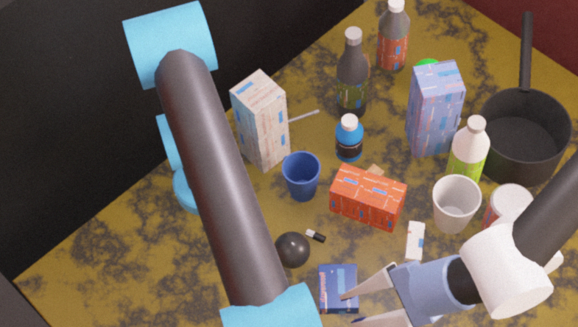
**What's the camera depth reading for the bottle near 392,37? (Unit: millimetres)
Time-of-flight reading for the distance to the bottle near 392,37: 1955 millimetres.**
1955 millimetres.

